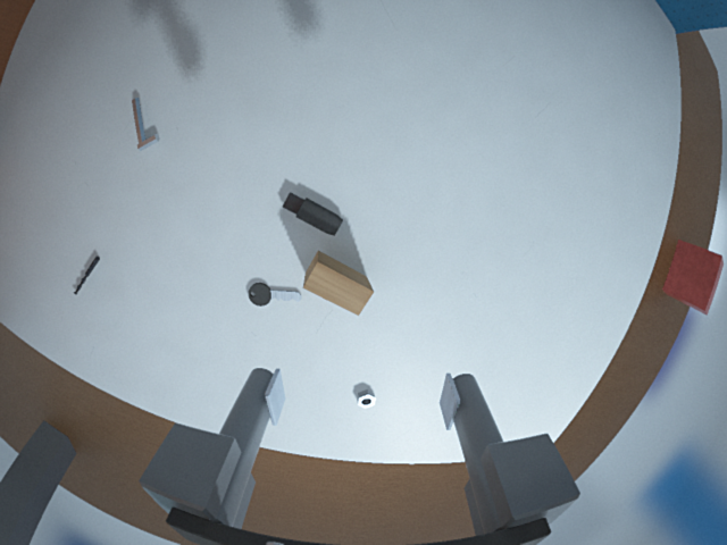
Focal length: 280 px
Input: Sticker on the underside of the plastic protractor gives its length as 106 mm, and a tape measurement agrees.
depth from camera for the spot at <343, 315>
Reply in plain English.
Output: Seen from the camera, the spot at <343, 315> lies at a depth of 232 mm.
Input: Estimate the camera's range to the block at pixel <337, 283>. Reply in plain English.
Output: Seen from the camera, the block at pixel <337, 283> lies at a depth of 188 mm.
